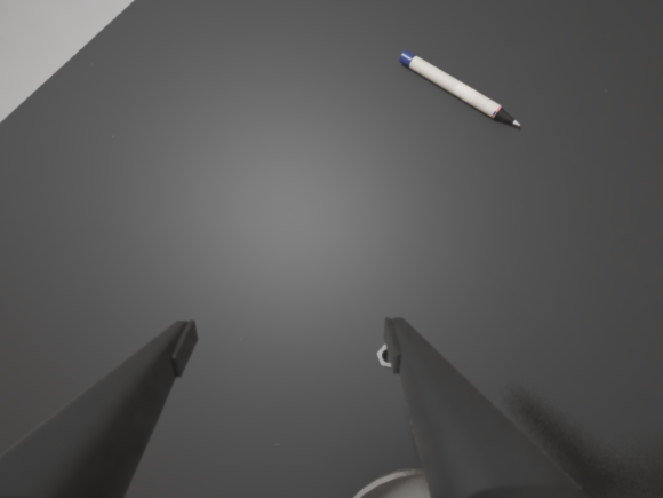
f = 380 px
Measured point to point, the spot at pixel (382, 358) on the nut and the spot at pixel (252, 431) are 129 millimeters apart.
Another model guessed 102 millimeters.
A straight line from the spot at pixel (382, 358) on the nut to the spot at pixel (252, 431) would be 129 millimeters long.
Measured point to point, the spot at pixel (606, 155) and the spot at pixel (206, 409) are 373 millimeters apart.
